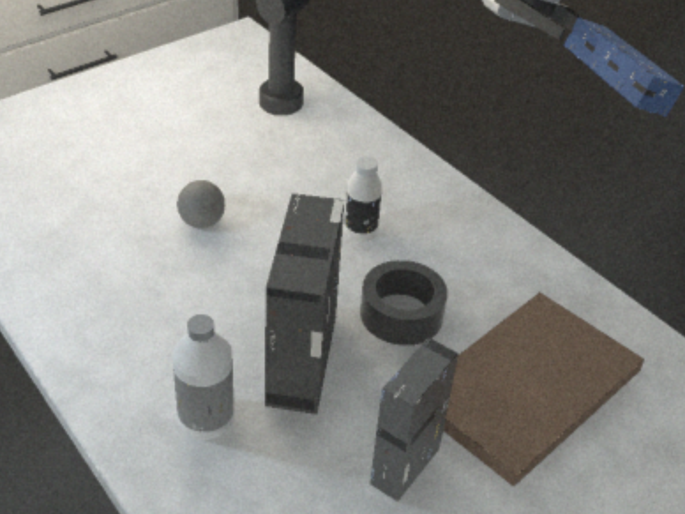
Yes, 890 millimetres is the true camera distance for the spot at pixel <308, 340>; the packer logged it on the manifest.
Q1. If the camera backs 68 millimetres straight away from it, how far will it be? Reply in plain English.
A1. That comes to 958 millimetres.

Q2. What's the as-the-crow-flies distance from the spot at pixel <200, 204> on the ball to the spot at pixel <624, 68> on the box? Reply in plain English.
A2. Straight line: 475 millimetres.

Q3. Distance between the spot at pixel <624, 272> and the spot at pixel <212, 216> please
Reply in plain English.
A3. 1113 millimetres

